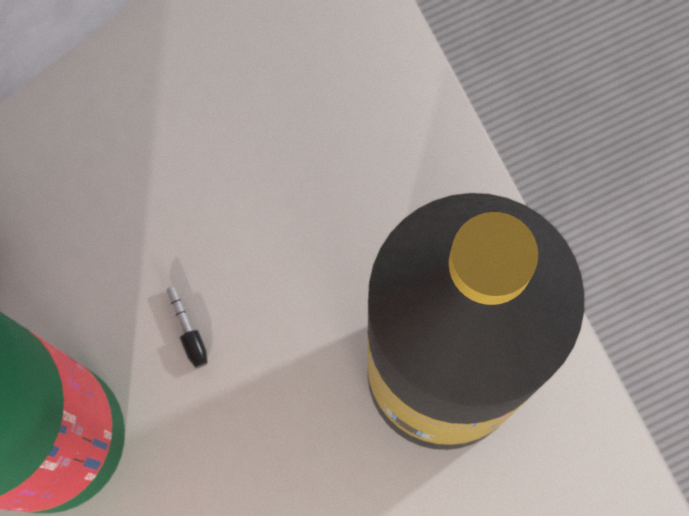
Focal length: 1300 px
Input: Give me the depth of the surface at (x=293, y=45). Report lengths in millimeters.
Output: 799
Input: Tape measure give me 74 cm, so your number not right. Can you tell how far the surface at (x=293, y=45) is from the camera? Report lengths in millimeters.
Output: 740
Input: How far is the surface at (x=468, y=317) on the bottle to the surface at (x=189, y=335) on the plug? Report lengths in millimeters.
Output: 283
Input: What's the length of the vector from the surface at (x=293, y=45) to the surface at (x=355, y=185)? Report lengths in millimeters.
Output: 90
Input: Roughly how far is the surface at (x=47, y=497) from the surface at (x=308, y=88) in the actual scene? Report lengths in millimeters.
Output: 271
